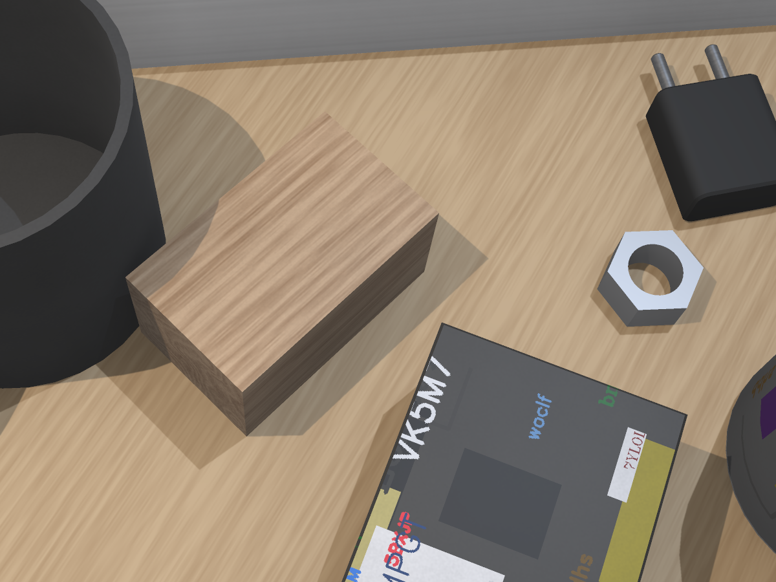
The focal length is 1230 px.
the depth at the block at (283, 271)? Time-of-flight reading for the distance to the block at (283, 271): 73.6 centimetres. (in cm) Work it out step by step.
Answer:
Distance ~ 73.6 cm (as stated)
There's nothing to calculate: the depth is 73.6 cm.
